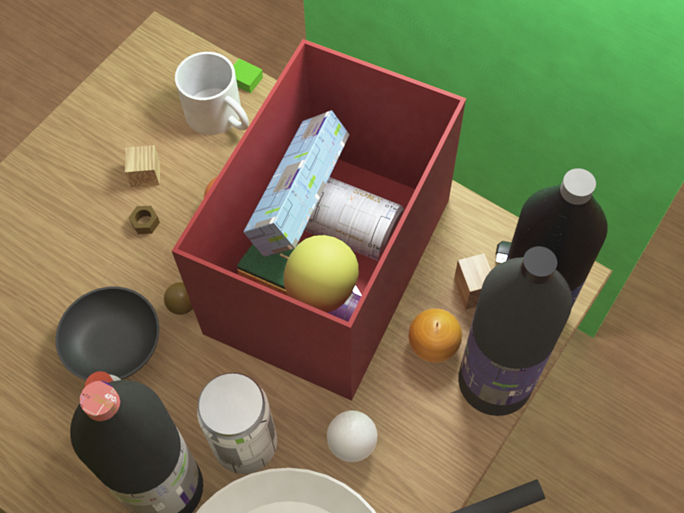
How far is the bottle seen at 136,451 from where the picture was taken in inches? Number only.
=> 33
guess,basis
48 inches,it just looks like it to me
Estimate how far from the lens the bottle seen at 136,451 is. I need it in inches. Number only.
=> 33
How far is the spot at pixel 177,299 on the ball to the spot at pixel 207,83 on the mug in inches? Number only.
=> 13
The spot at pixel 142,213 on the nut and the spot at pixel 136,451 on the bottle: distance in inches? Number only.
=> 18
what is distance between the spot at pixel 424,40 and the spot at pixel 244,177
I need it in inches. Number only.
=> 28
